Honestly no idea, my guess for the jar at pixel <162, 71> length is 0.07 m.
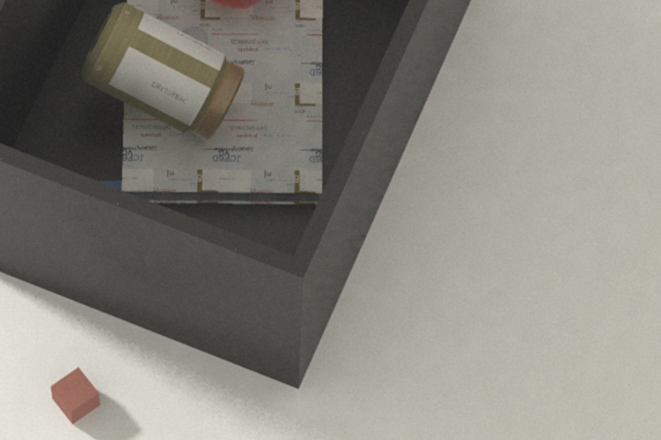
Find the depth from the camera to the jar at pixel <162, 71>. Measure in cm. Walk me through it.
Real size ≈ 11.6 cm
Edge pixels: (96, 37), (229, 106)
Size in pixels = √((229 - 96)² + (106 - 37)²) = 150 px
Focal length ≈ 3380 px
Depth = focal length · real size / size in pixels = 3380 · 11.6 / 150 = 261.4 cm
